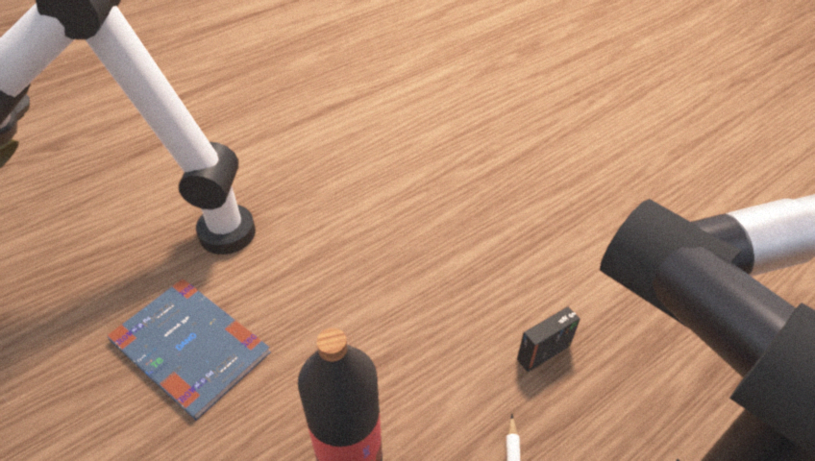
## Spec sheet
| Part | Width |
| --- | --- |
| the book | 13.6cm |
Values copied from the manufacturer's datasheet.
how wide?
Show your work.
True size ≈ 13.6 cm (as stated)
So the width is 13.6 cm.
